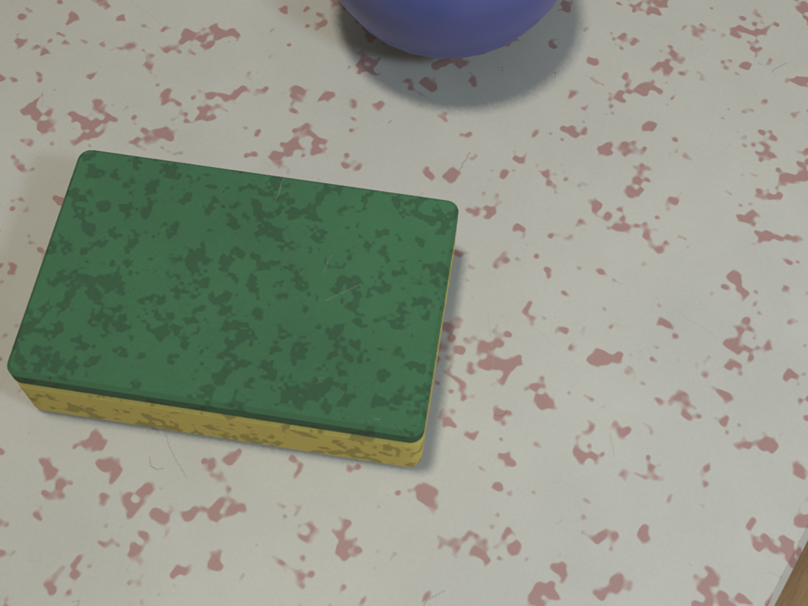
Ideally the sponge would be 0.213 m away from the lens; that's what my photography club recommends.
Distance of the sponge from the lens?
Around 0.266 m
